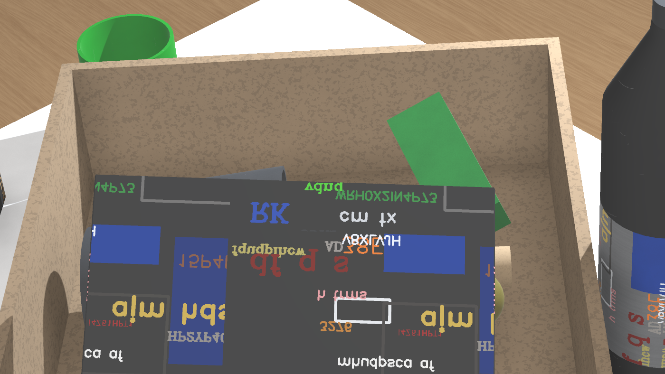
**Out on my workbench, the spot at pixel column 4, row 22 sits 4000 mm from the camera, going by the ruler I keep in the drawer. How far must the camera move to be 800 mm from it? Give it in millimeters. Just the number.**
3200

